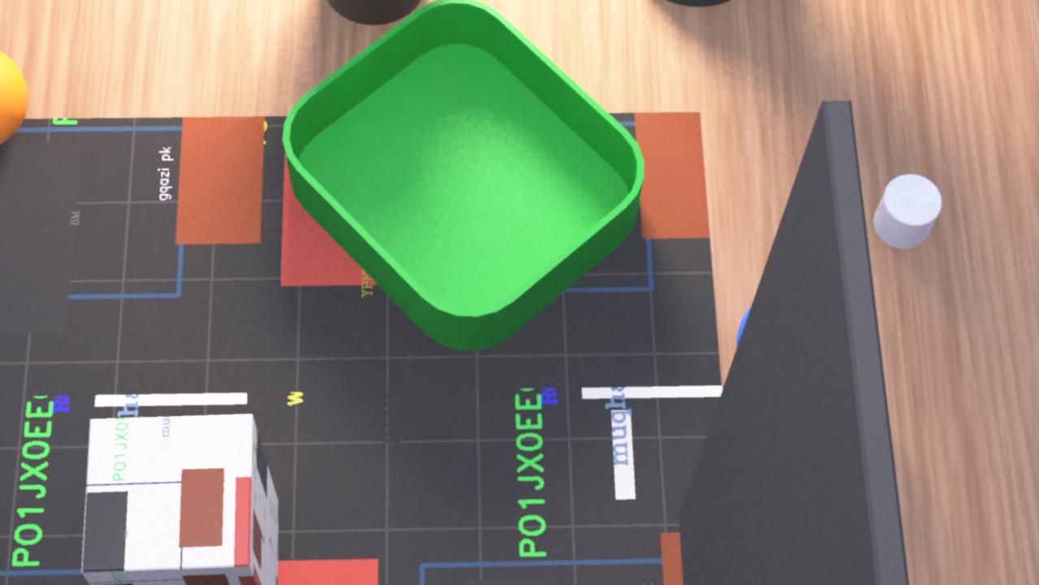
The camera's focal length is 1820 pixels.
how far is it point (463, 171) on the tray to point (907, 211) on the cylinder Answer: around 9.8 inches
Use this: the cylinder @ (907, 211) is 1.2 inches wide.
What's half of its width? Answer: 0.6 inches
